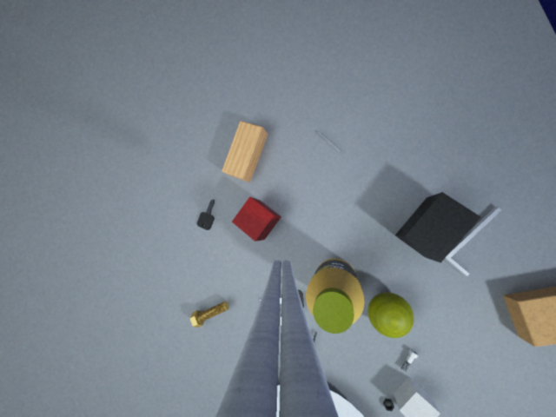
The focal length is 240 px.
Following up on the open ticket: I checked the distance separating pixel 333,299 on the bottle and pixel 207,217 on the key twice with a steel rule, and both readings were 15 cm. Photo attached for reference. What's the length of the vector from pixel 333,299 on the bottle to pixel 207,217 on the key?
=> I'll go with the given 15 cm.
